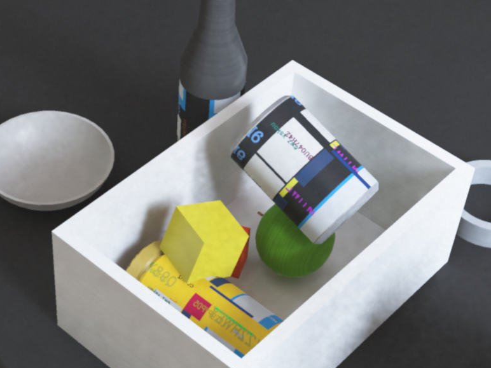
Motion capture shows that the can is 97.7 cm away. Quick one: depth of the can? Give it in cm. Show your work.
Distance = 97.7 cm (your figure)
Answer: 97.7 cm
